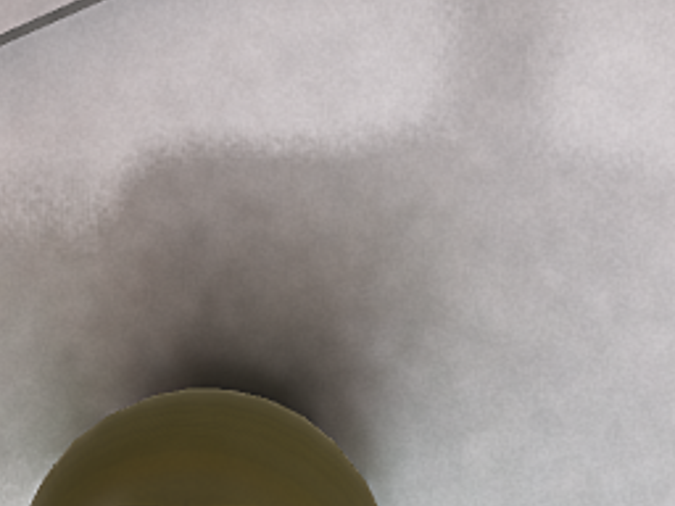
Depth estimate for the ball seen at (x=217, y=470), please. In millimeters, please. 162
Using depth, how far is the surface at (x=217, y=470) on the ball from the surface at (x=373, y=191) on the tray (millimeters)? 57
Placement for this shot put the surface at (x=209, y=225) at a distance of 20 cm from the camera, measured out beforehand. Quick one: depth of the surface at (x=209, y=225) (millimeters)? 200
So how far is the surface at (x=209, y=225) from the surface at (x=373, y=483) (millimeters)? 53
